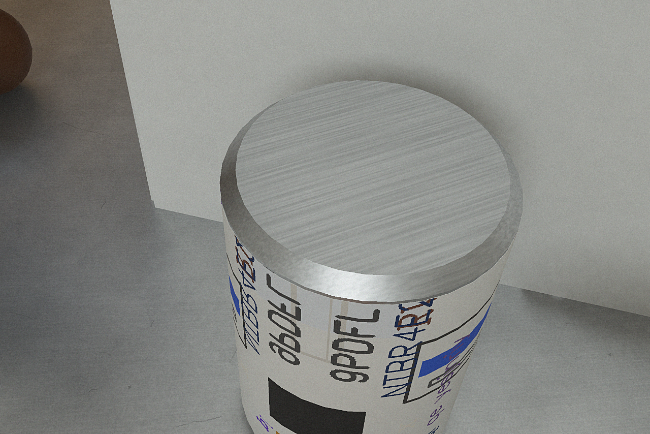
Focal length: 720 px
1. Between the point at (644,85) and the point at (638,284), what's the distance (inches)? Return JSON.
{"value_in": 3.6}
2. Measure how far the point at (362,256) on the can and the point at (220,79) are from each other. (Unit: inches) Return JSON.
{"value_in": 4.6}
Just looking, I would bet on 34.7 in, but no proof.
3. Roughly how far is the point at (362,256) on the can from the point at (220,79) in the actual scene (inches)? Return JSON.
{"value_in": 4.6}
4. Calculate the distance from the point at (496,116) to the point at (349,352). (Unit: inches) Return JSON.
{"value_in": 4}
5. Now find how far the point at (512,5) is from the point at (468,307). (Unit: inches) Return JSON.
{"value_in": 3.5}
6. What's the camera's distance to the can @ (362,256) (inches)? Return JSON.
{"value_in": 6.1}
